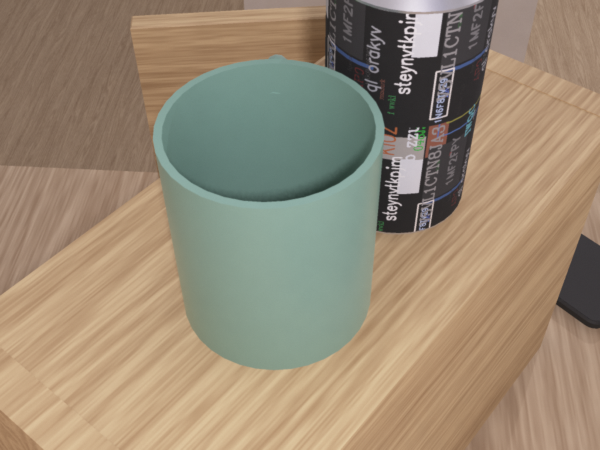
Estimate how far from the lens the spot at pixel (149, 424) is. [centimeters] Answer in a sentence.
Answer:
The z-distance from the camera to the spot at pixel (149, 424) is 30 cm.
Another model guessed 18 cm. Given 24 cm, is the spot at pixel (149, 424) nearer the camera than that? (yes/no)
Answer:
No
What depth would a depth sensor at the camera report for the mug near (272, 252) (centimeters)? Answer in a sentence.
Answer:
The camera is separated from the mug near (272, 252) by 27 cm.
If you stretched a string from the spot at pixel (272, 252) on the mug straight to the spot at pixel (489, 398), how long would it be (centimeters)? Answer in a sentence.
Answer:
As the crow flies, the spot at pixel (272, 252) on the mug to the spot at pixel (489, 398) is 29 cm.
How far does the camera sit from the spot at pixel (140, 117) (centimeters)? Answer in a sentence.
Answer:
The scene depth at the spot at pixel (140, 117) is 207 cm.
